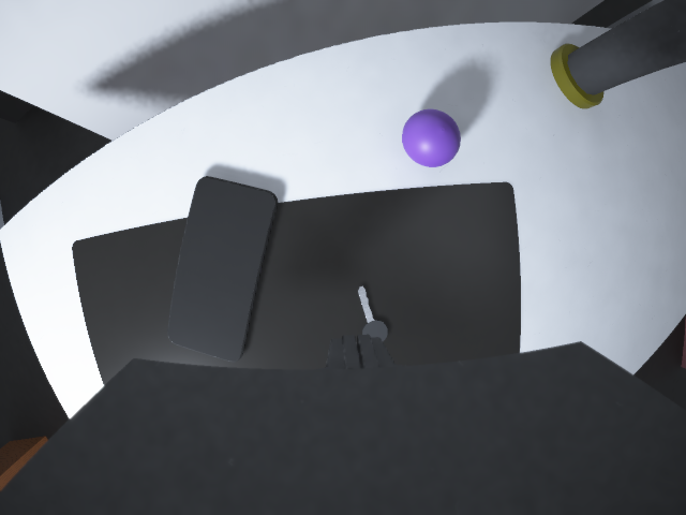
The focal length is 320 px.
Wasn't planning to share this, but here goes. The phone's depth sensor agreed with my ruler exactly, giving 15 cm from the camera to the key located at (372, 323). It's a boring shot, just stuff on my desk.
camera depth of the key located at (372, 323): 15 cm
